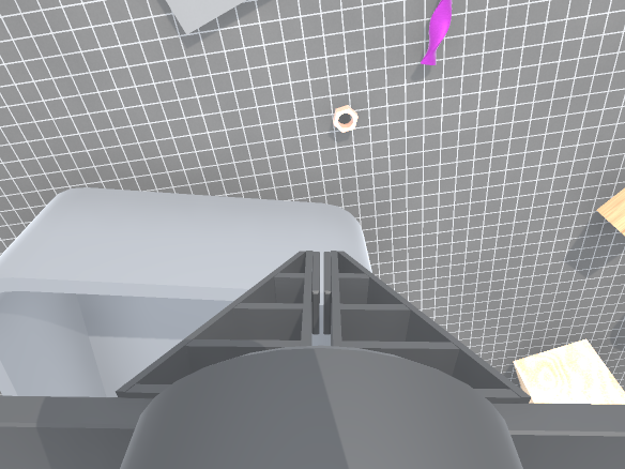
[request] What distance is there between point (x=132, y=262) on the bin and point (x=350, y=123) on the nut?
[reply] about 10.8 cm
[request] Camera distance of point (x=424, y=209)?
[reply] about 22 cm
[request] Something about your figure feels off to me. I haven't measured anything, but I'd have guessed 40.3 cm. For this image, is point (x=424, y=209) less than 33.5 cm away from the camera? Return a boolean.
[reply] true
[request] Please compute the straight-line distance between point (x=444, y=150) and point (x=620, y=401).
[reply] about 18.5 cm
